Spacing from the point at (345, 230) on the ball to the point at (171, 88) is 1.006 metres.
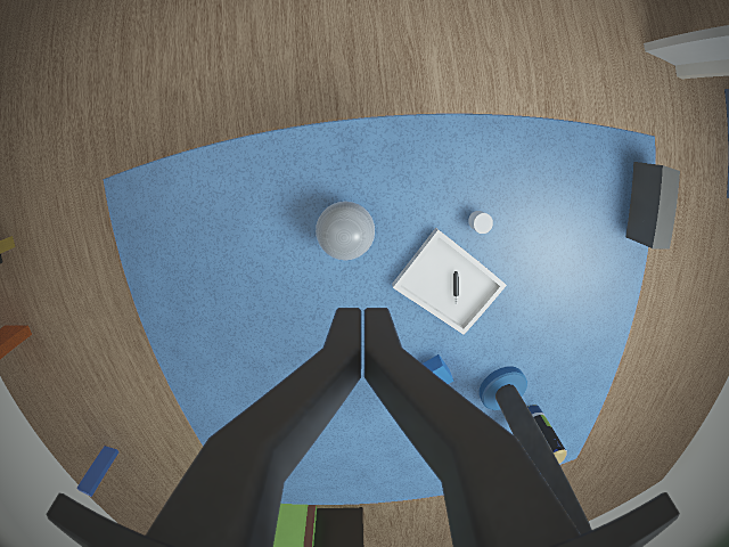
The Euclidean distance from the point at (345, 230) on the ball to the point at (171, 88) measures 1.006 metres.
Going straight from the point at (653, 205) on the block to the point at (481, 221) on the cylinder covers 0.244 metres.
